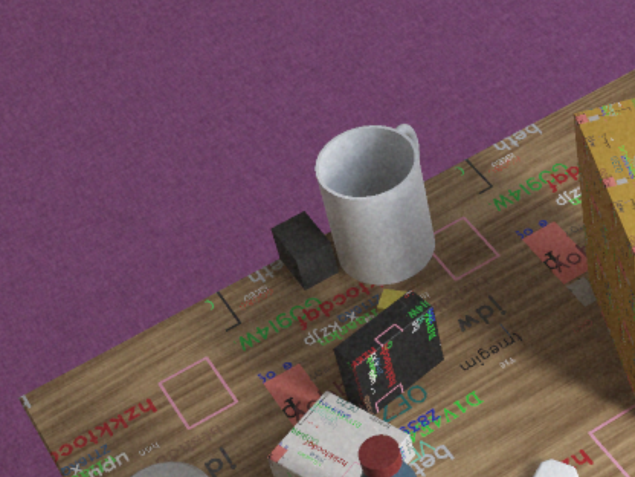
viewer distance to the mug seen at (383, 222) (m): 1.39
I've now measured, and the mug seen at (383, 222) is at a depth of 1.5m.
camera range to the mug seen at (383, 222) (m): 1.5
